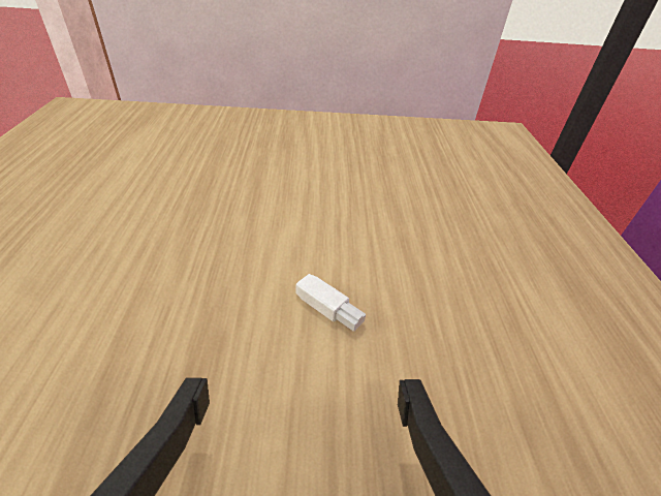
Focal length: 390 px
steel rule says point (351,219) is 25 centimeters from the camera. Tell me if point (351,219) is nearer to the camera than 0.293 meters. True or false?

true

